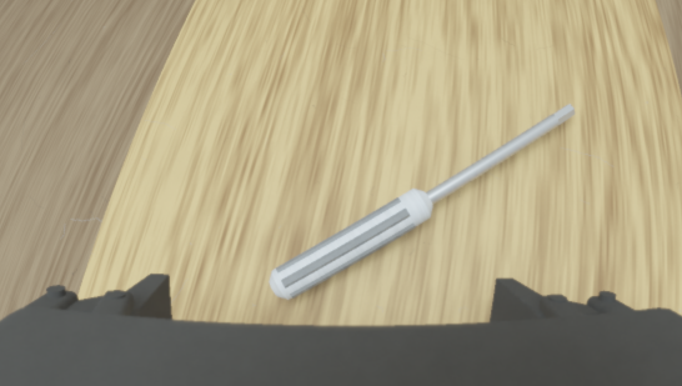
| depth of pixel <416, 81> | 20.4 cm |
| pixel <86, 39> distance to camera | 27.9 cm |
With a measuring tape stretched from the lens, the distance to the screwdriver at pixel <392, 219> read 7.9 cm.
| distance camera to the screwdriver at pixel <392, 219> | 7.9 cm |
